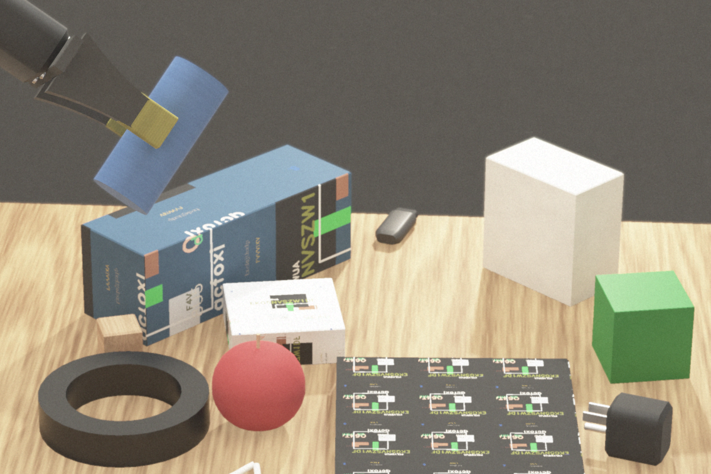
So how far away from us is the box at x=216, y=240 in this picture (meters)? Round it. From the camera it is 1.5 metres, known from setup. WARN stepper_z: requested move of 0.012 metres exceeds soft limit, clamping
1.5 metres
